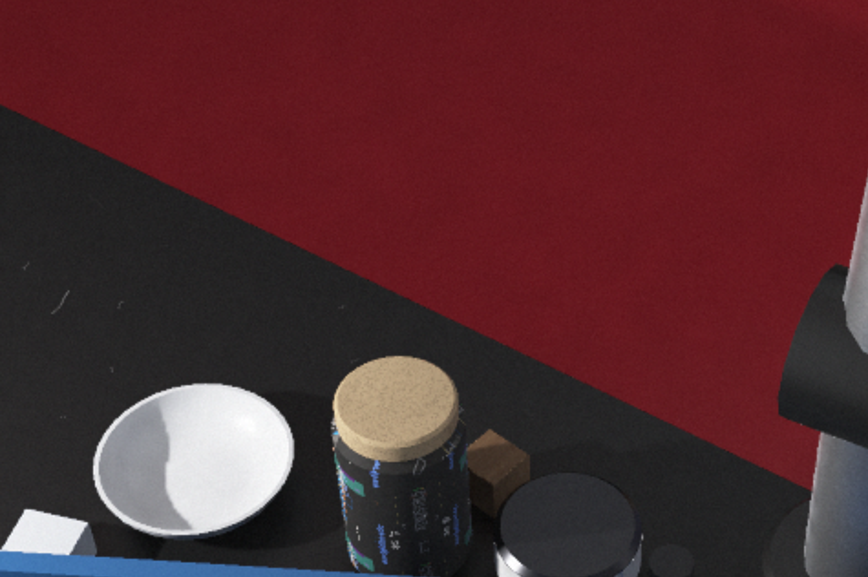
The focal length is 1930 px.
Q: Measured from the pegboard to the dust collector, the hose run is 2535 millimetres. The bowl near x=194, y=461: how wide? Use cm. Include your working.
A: Depth ~ 114.3 cm
Edge pixels: (98, 493), (289, 430)
Span in the image = sqrt((289 - 98)**2 + (493 - 430)**2) = 201 px
Actual span = depth * span in the image / focal length = 114.3 * 201 / 1930 = 11.9 cm
